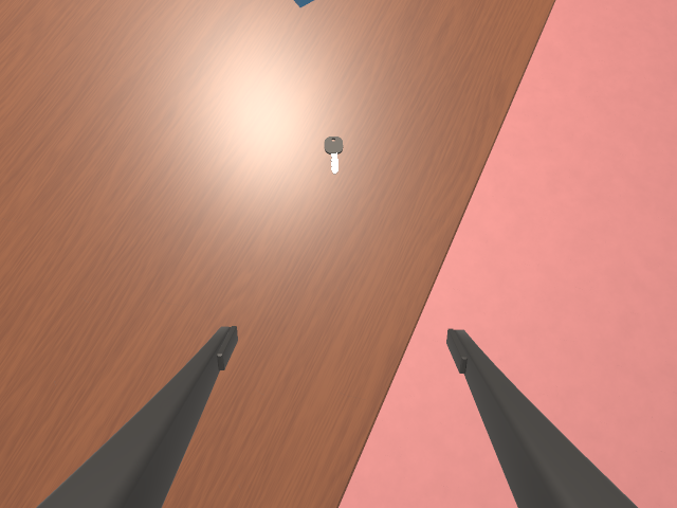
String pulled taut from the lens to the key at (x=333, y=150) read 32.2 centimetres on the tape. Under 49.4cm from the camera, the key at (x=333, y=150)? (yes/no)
yes

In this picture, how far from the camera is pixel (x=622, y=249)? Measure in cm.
102.6cm

